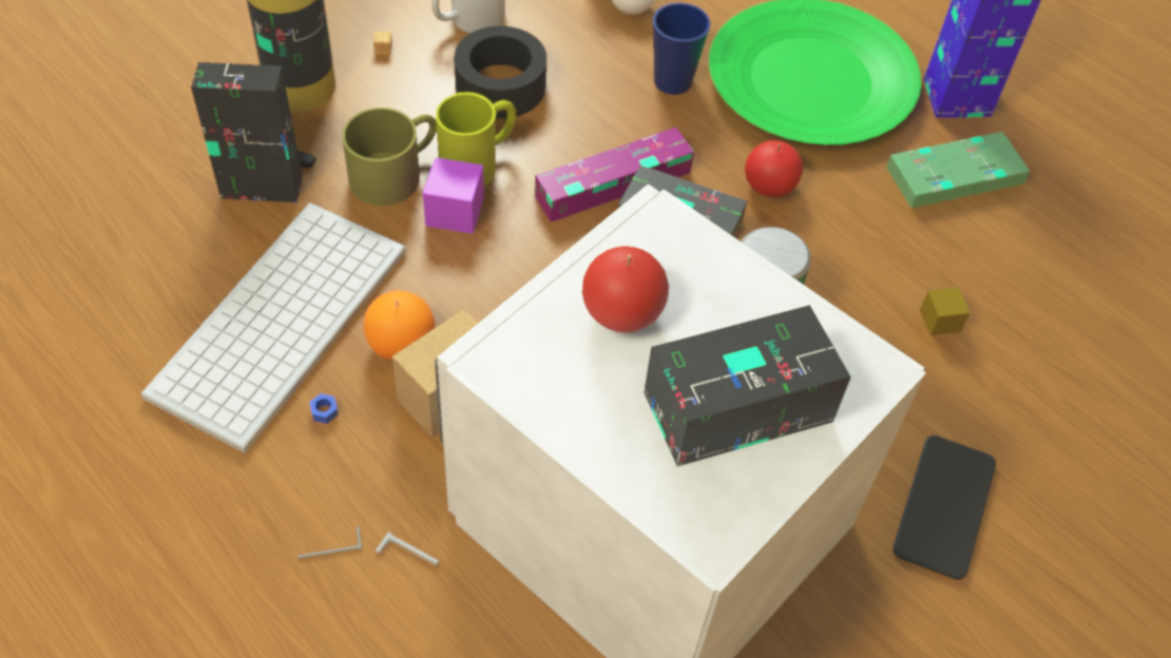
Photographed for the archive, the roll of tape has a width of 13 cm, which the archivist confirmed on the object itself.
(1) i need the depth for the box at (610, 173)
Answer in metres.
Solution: ~1.59 meters
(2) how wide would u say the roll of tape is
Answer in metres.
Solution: 0.13 meters
